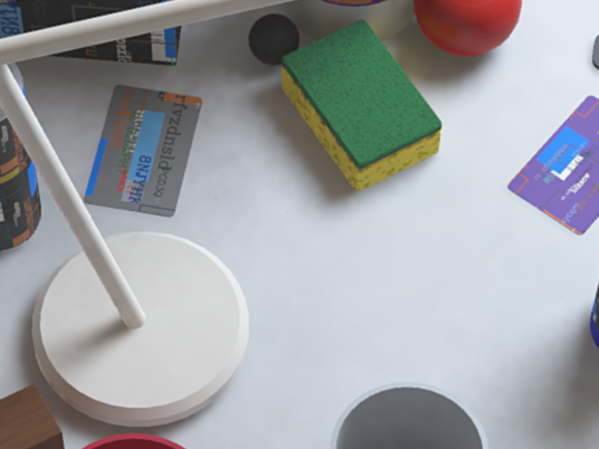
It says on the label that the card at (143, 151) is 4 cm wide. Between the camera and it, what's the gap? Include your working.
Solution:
True size ≈ 4.0 cm (your figure)
Edge pixels: (99, 139), (187, 161)
Size in the image = √((187 - 99)² + (161 - 139)²) = 91 px
Focal length ≈ 2320 px
Depth = focal length × true size / size in the image = 2320 × 4.0 / 91 = 102.0 cm
